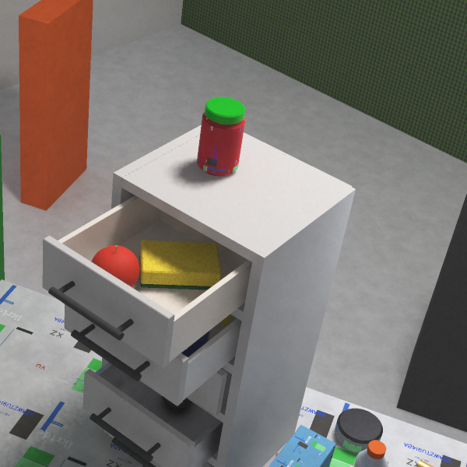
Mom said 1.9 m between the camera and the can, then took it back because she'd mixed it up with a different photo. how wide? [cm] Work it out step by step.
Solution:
Depth ≈ 169.4 cm
Edge pixels: (336, 423), (380, 438)
Size in pixels = √((380 − 336)² + (438 − 423)²) = 46 px
Focal length ≈ 930 px
True size = depth × size in pixels / focal length = 169.4 × 46 / 930 = 8.4 cm
